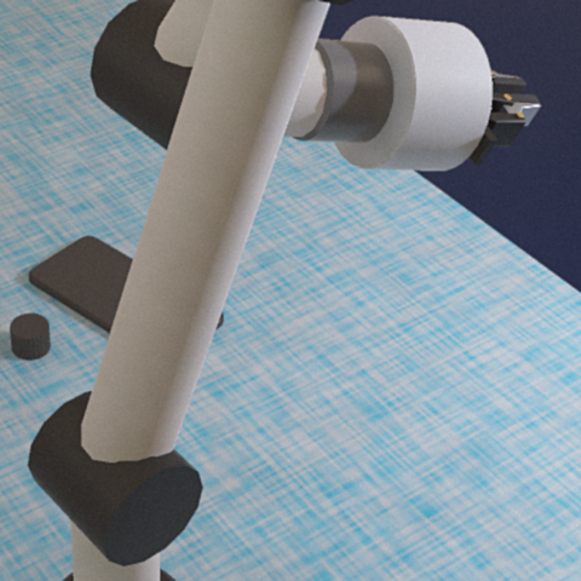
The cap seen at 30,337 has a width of 2.8 centimetres.
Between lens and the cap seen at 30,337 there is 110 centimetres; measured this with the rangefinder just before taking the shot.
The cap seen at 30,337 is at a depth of 110 centimetres.
